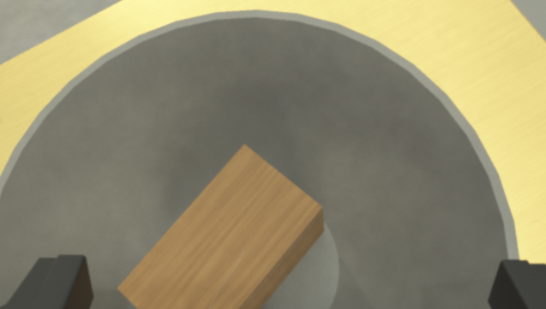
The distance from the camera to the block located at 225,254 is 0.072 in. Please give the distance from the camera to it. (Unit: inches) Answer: It looks closer to 6.5 in, so I'd double-check that 0.072 in.
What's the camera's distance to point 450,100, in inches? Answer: Looks like 6.5 in.
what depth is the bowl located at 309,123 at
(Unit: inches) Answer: The camera is 8.4 in from the bowl located at 309,123.
